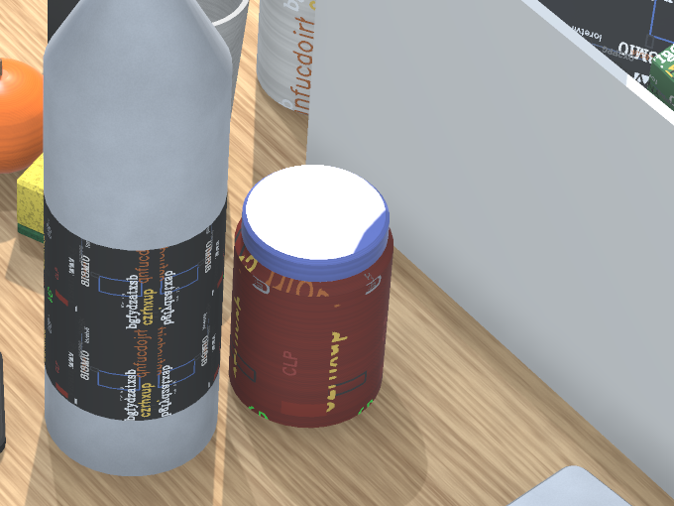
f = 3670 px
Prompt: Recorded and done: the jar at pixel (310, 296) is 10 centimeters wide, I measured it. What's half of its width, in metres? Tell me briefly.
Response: That comes to 0.05 m.

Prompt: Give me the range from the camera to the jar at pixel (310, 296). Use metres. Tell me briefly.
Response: The depth at the jar at pixel (310, 296) is 2.29 m.

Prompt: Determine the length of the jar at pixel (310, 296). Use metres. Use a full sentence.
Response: The span of the jar at pixel (310, 296) along its longest direction is 0.17 m.

